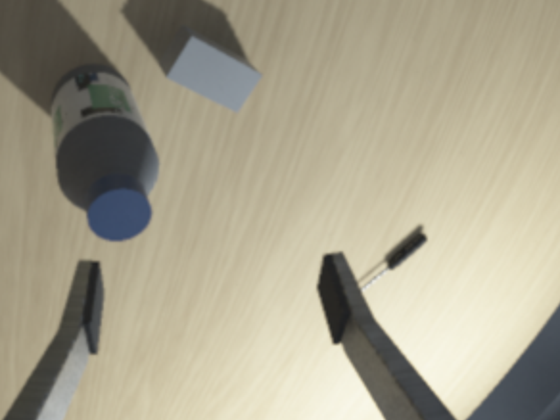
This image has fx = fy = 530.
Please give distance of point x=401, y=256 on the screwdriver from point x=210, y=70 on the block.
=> around 30.8 centimetres
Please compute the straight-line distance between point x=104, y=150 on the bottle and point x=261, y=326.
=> around 33.2 centimetres
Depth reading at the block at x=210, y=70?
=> around 31.4 centimetres
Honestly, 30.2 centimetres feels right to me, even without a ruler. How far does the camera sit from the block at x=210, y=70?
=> around 31.4 centimetres
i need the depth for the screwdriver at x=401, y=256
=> around 53.6 centimetres
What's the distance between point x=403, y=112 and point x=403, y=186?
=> around 8.2 centimetres
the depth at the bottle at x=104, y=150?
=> around 23.8 centimetres
